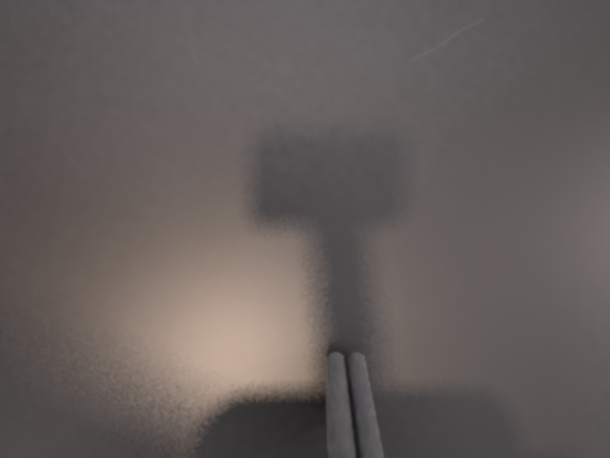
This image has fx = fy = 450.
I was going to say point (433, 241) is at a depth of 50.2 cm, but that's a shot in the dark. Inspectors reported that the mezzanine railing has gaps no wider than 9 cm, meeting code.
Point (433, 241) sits 12.9 cm from the camera.
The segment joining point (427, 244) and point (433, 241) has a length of 0.2 cm.
